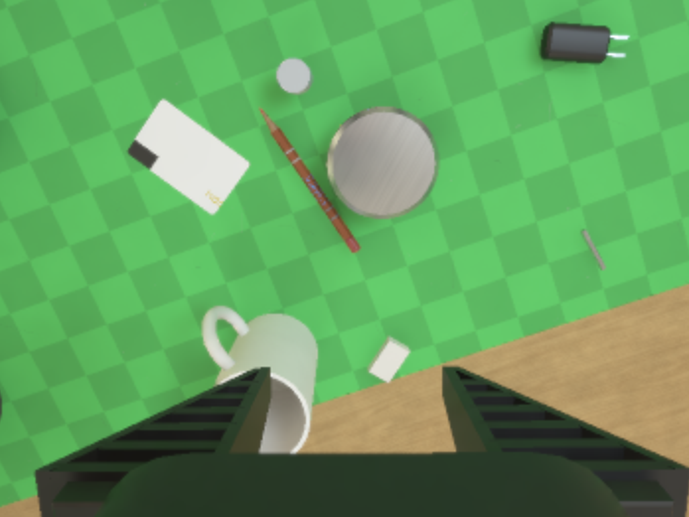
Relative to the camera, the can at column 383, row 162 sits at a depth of 427mm.
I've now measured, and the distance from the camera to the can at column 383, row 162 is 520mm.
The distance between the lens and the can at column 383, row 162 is 520mm.
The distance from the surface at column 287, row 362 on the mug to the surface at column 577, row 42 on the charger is 386mm.
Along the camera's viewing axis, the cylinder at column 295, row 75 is 499mm out.
